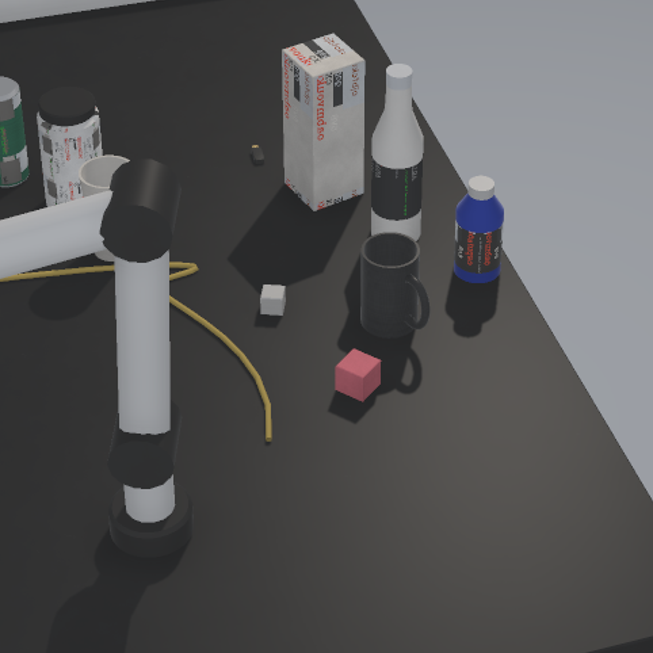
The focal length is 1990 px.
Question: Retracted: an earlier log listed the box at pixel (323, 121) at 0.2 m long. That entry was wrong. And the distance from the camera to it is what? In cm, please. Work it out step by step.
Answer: Real size ≈ 21.2 cm
Endpoints: (323, 37), (323, 207)
Apparent size = 207 - 37 = 170 px
Depth = focal length * real size / apparent size = 1990 * 21.2 / 170 = 248.2 cm
